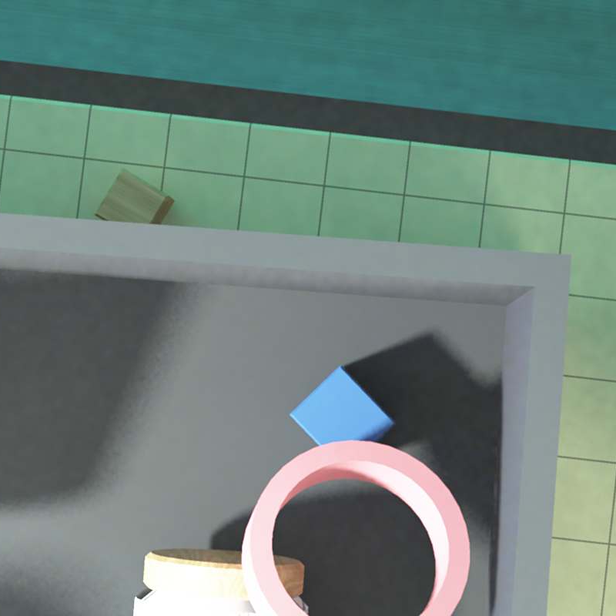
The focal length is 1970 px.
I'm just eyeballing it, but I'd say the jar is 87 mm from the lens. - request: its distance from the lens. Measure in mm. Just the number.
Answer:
836
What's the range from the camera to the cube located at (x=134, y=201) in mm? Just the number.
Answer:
894
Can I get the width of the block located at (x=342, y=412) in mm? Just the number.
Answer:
31
